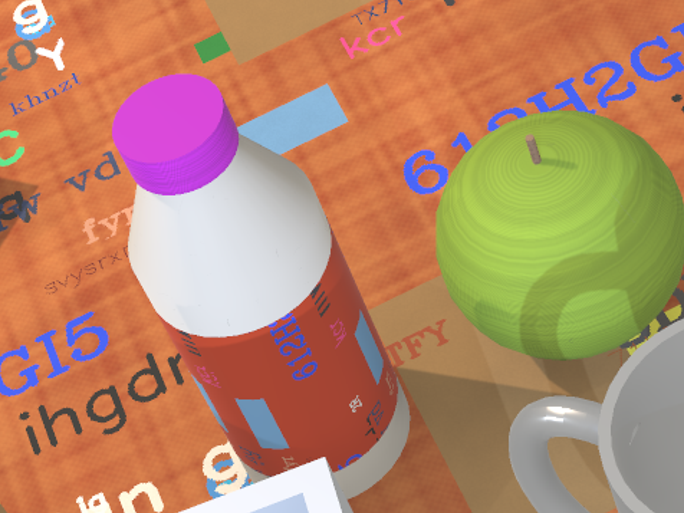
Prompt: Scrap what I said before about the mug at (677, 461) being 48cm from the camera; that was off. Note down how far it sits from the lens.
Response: 55.8cm

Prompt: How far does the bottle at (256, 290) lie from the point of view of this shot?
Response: 58cm

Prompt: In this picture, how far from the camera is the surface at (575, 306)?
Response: 62.1cm

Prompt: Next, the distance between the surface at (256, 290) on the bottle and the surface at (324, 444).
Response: 7.2cm

